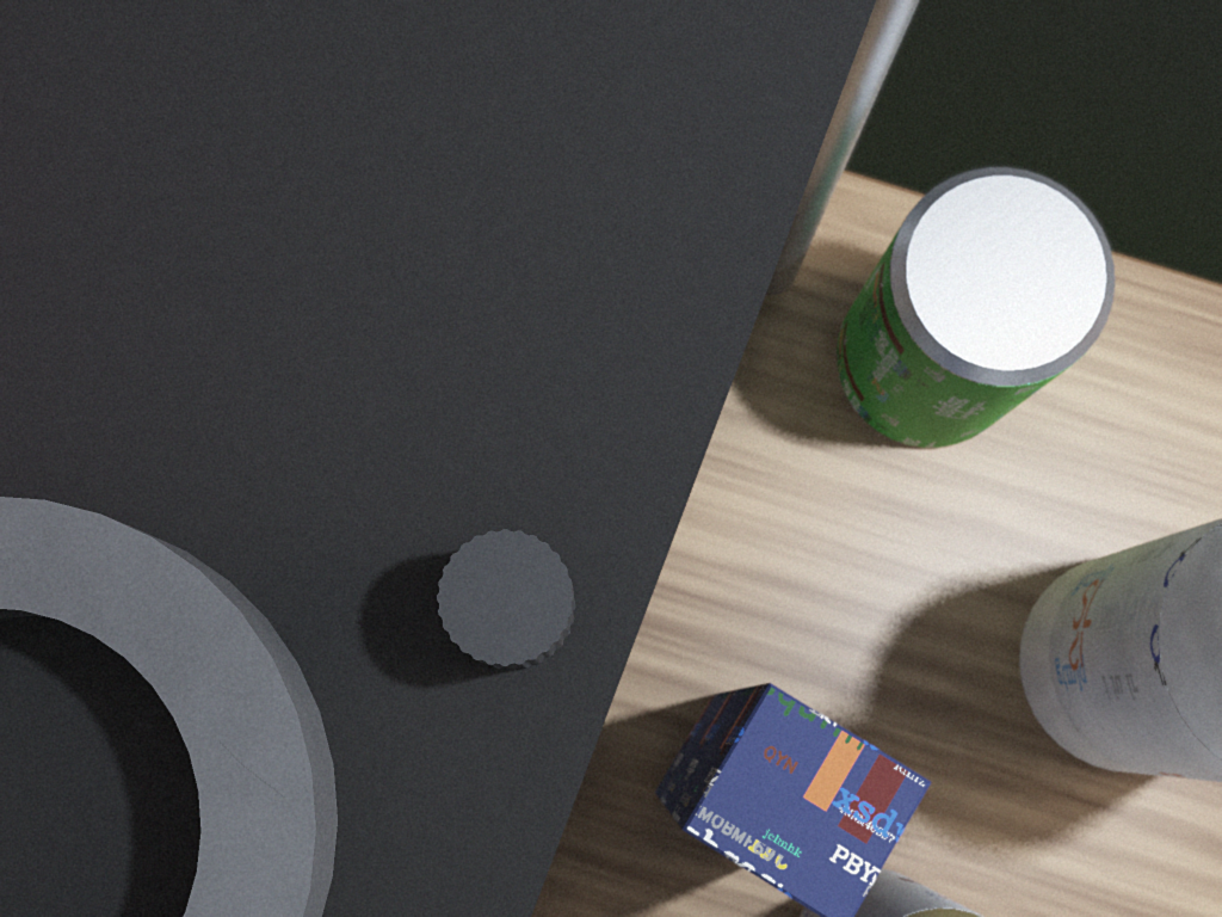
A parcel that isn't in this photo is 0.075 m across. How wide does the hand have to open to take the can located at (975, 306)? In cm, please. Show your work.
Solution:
Depth ≈ 49.5 cm
Edge pixels: (904, 220), (1034, 392)
Apparent span = sqrt((1034 - 904)^2 + (392 - 220)^2) = 216 px
Focal length ≈ 1690 px
Physical span = depth * apparent span / focal length = 49.5 * 216 / 1690 = 6.3 cm
